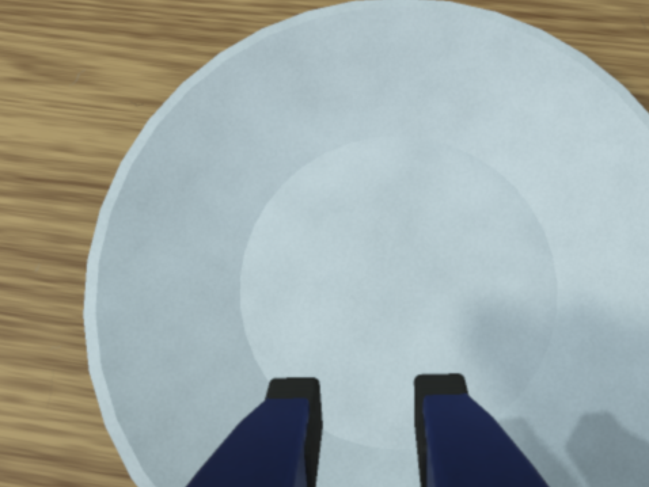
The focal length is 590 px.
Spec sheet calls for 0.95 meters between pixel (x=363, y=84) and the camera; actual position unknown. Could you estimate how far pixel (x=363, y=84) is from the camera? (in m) 0.177 meters.
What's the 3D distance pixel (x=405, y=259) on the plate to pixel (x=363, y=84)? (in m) 0.054 meters.
